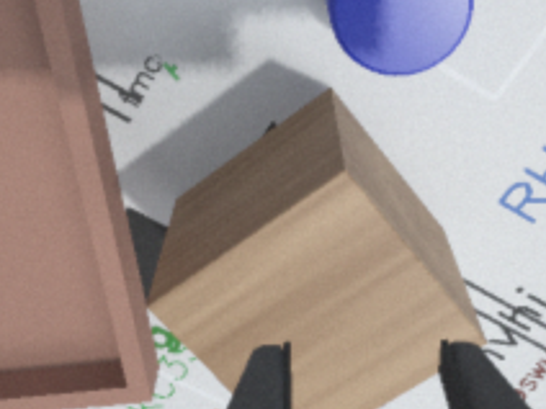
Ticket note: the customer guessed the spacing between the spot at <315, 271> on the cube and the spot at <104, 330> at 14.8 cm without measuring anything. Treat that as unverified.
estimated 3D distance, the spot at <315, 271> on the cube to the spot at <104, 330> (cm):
8.9
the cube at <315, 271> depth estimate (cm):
16.5
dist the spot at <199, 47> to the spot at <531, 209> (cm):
9.7
